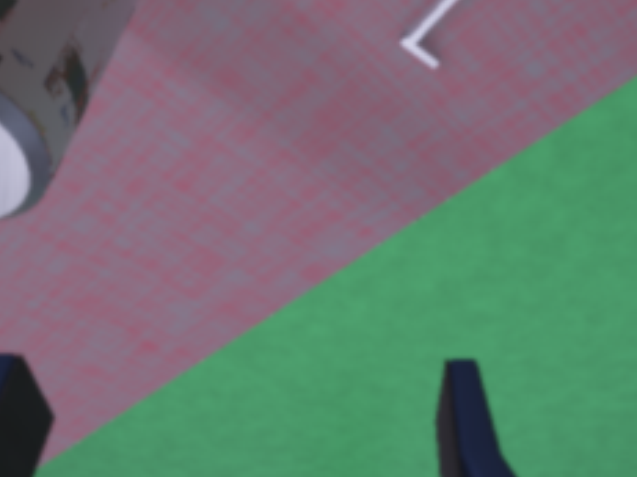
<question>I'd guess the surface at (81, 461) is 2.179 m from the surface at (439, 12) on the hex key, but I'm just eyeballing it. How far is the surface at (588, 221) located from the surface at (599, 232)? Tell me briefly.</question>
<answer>Just about 0.047 m.</answer>
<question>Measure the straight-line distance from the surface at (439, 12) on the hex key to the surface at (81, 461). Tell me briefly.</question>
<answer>~2.459 m</answer>
